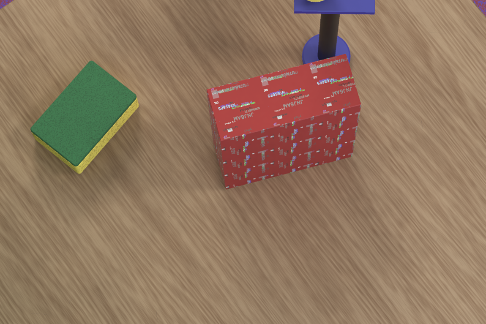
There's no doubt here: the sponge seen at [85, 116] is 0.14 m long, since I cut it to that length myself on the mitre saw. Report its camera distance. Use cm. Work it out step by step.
True size = 14.0 cm (as stated)
Endpoints: (53, 153), (117, 79)
Apparent size = sqrt((117 - 53)^2 + (153 - 79)^2) = 98 px
Focal length: about 1600 px
Distance from the camera = focal length * true size / apparent size = 1600 * 14.0 / 98 = 228.6 cm
